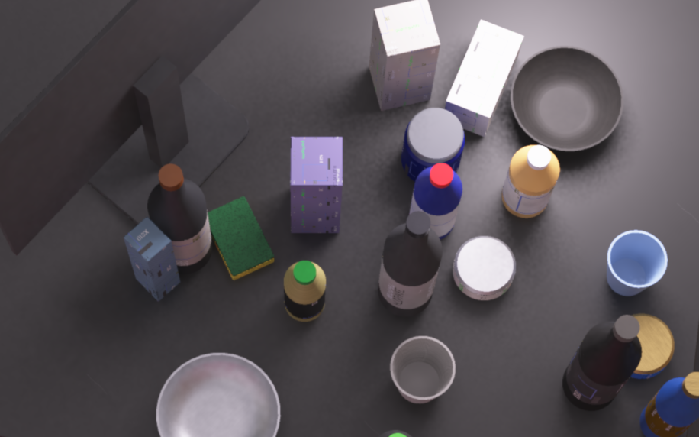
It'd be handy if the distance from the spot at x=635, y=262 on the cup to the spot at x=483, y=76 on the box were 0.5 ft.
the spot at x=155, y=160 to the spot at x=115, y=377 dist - 1 ft
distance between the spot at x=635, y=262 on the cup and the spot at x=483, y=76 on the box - 1.1 ft
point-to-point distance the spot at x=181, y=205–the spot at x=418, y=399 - 1.3 ft
